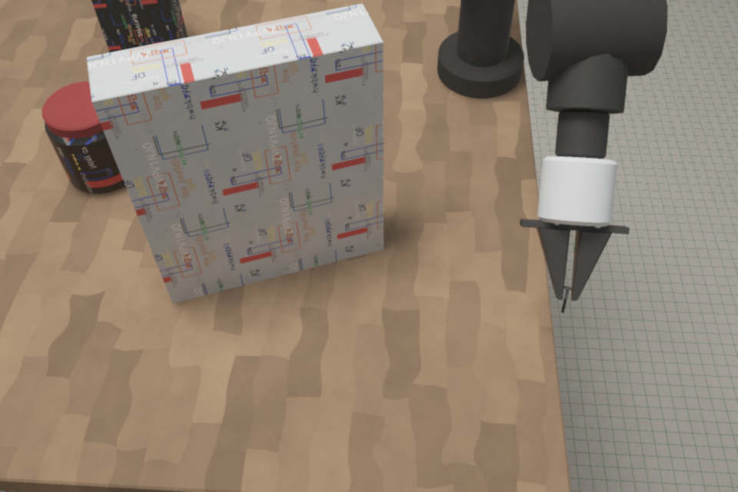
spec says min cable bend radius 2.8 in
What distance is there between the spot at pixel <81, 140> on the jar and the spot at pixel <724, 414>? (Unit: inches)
55.5
